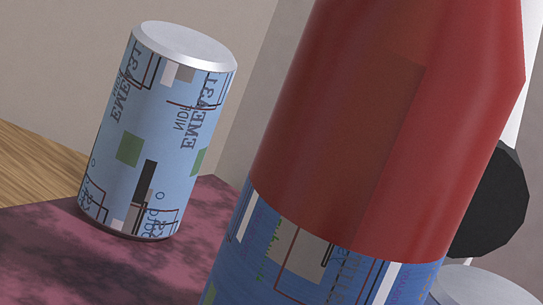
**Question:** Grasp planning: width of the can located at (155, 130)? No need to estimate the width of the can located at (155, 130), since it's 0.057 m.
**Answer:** 0.057 m

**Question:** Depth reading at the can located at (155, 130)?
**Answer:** 0.672 m

